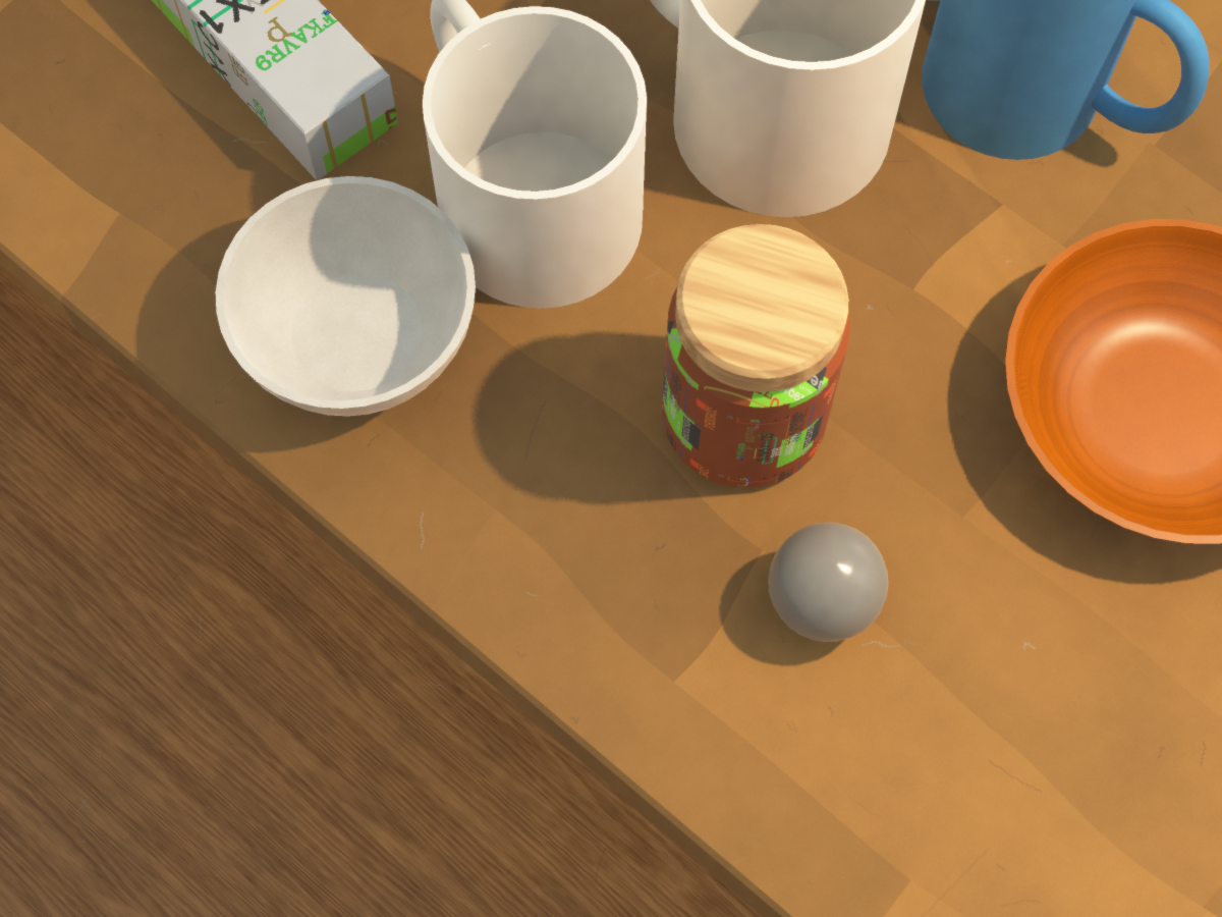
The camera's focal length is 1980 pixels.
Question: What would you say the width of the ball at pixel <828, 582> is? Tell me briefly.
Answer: 4.2 centimetres

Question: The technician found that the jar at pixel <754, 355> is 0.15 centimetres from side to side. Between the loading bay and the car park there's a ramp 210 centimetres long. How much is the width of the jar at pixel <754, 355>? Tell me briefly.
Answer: Roughly 6 centimetres. The 0.15 centimetres figure must have the wrong number or unit.

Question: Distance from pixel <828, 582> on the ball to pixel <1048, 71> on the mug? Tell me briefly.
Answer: 21.4 centimetres

